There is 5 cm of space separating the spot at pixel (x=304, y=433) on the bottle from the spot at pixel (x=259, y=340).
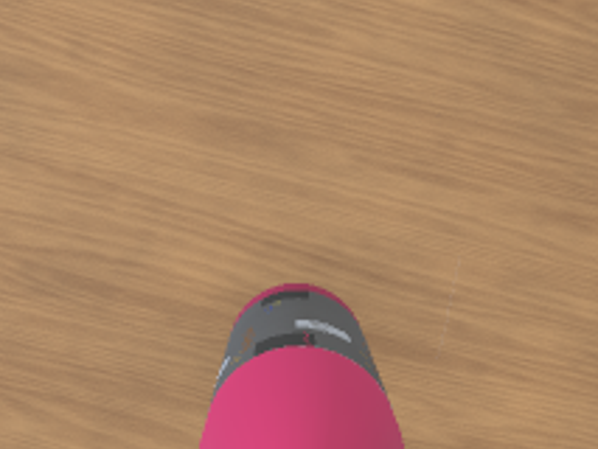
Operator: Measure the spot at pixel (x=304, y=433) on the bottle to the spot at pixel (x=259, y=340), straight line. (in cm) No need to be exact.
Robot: 5 cm
